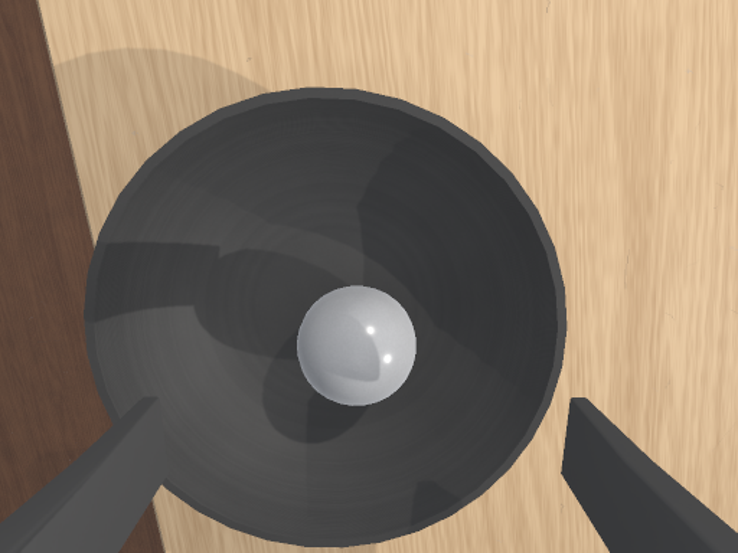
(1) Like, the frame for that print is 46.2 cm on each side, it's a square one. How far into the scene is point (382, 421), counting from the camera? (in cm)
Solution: 19.3 cm
